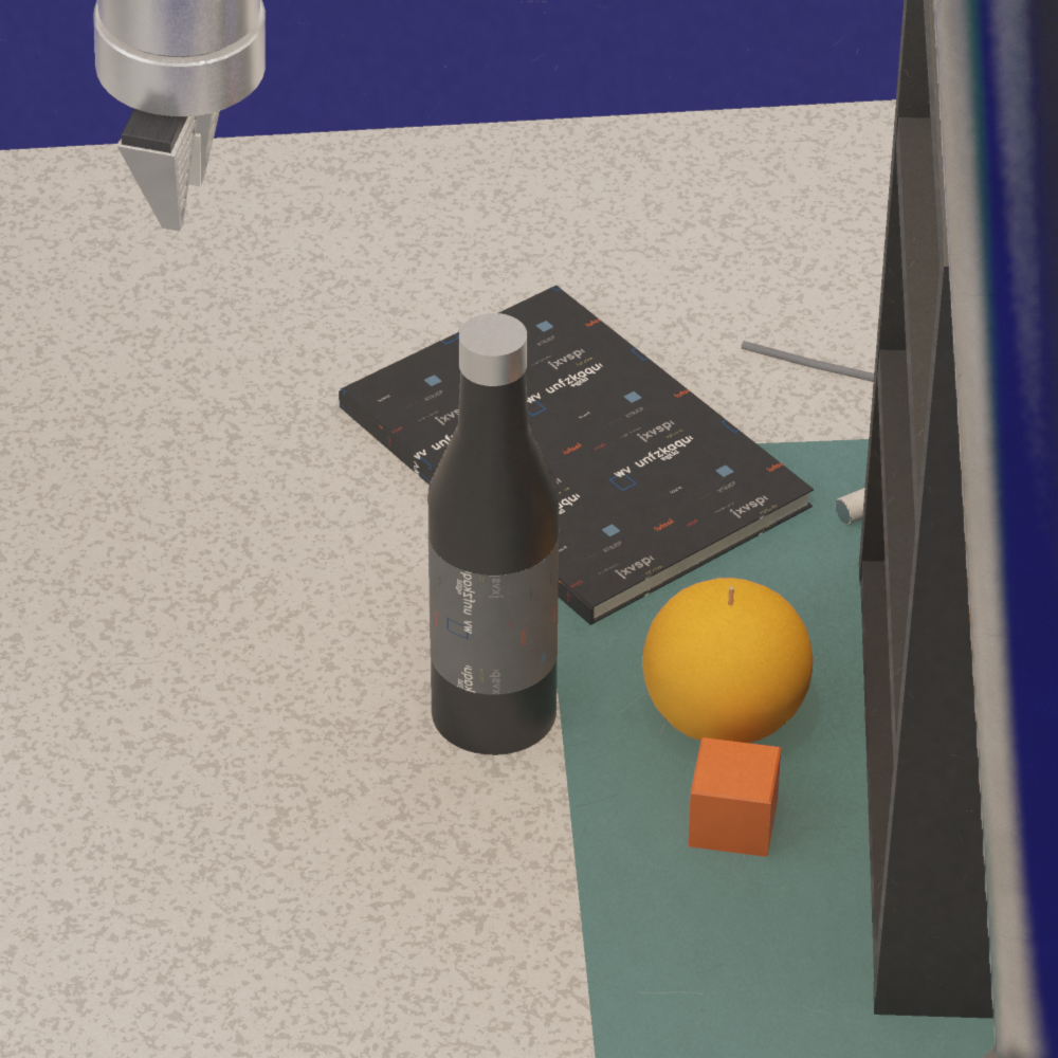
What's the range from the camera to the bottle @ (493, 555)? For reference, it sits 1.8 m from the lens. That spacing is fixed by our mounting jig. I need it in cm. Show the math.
Distance = 180.0 cm (given)
So the depth is 180.0 cm.
